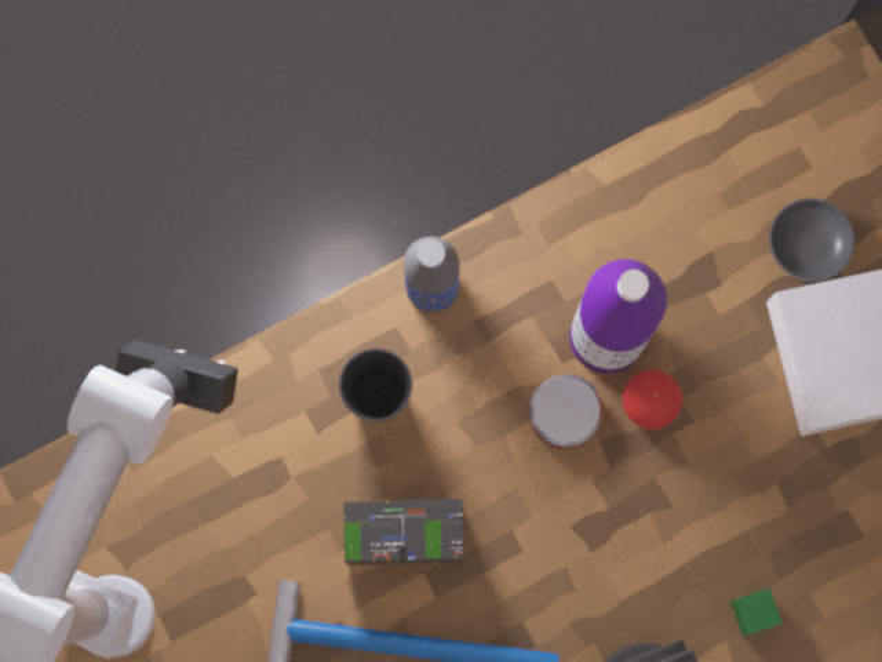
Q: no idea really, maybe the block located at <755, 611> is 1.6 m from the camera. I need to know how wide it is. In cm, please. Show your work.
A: Distance from the camera: about 202.1 cm
Endpoints: (736, 618), (775, 605)
Span in pixels = sqrt((775 - 736)^2 + (618 - 605)^2) = 41 px
Focal length: about 1770 px
True span = distance from the camera * span in pixels / focal length = 202.1 * 41 / 1770 = 4.7 cm
